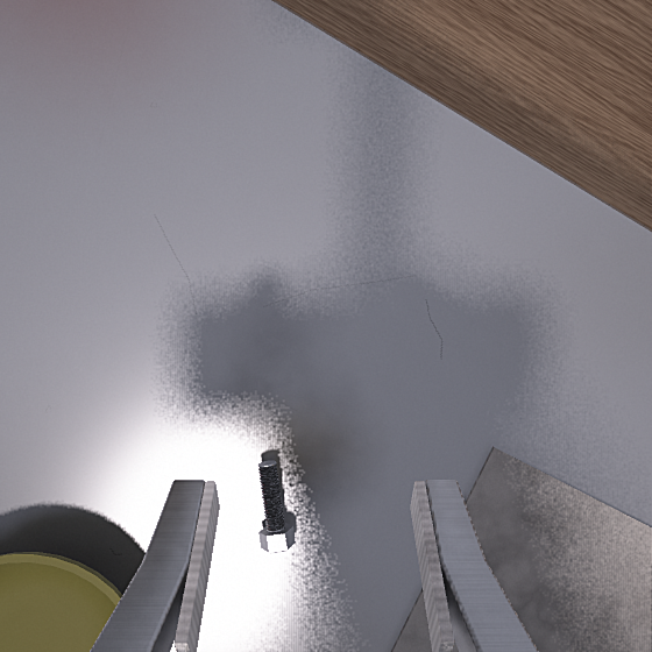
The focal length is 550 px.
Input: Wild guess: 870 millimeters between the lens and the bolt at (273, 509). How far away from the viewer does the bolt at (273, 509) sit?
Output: Roughly 222 millimeters.
